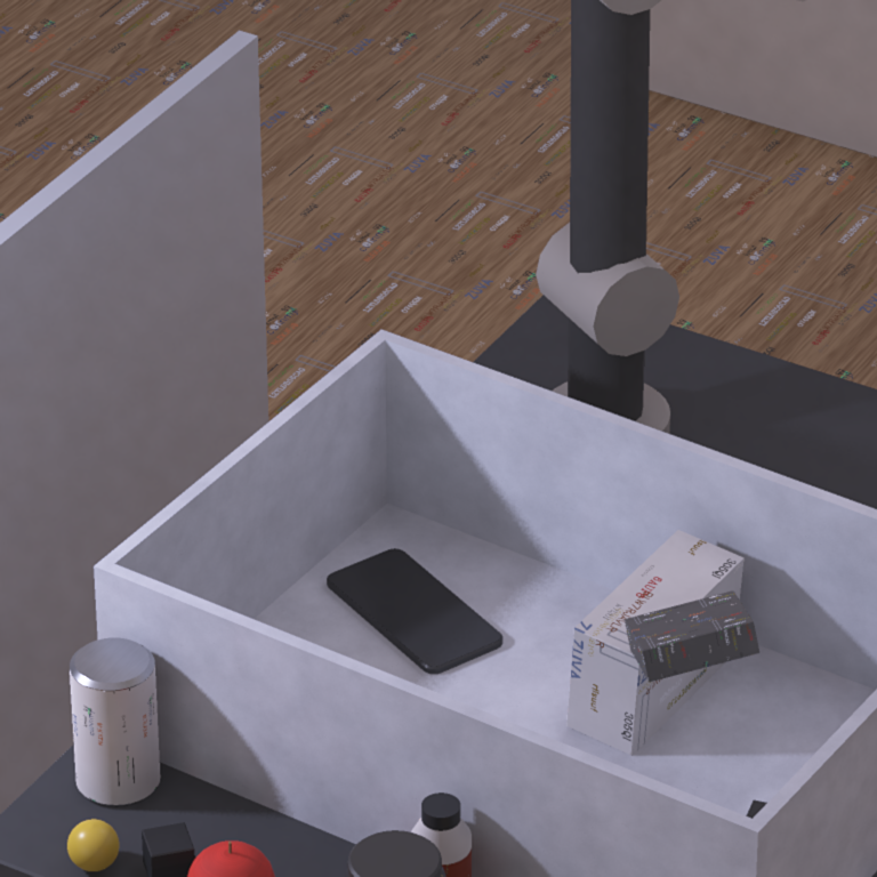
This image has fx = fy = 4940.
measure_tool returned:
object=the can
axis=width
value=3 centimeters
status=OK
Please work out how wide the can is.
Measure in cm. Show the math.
True span = 3.0 cm (as stated)
Answer: 3.0 cm
